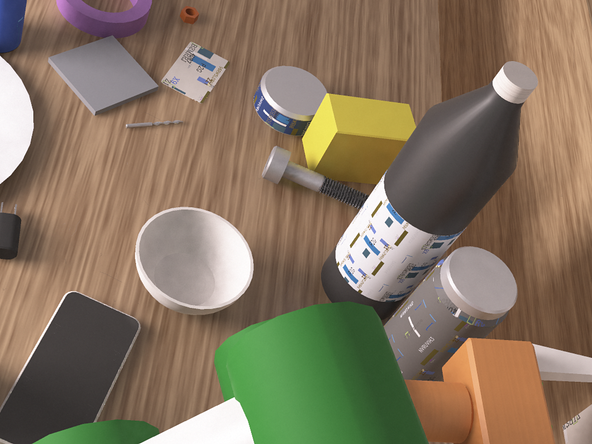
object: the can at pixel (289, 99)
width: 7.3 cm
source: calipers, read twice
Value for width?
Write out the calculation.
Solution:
Actual span ≈ 7.3 cm (as stated)
No estimate is needed, so the answer is 7.3 cm.
